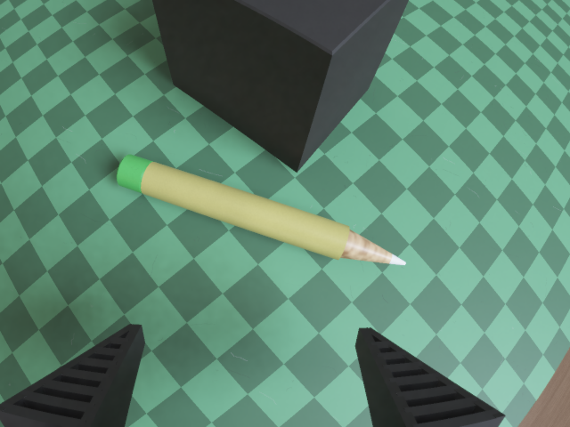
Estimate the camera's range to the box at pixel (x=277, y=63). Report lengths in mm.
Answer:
130
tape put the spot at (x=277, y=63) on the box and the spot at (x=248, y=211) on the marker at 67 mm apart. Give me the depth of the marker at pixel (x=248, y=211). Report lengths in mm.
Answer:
168
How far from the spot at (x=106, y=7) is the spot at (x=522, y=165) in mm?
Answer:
305
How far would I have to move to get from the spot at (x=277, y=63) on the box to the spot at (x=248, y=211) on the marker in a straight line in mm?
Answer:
67
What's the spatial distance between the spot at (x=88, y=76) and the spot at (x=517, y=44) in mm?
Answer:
324
